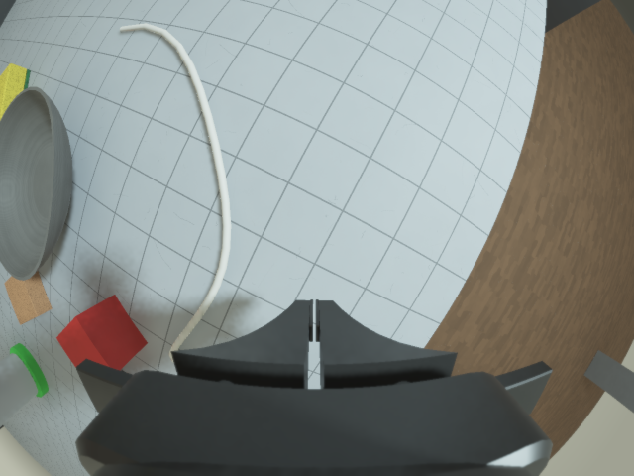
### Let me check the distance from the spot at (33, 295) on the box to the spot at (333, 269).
0.315m

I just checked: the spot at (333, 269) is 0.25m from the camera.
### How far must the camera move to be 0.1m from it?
0.15m

